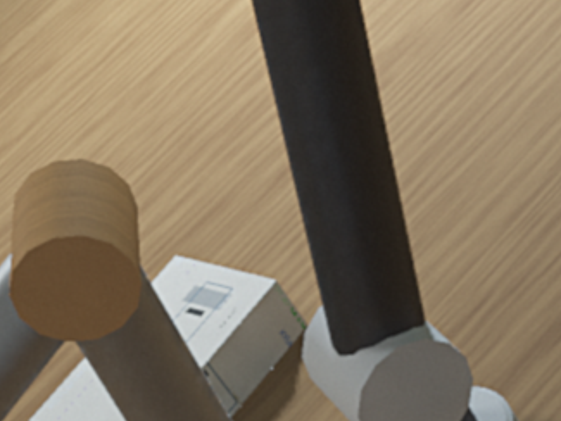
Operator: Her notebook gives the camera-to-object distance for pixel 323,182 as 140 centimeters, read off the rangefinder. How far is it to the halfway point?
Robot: 70 centimeters
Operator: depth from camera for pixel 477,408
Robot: approximately 156.6 centimeters
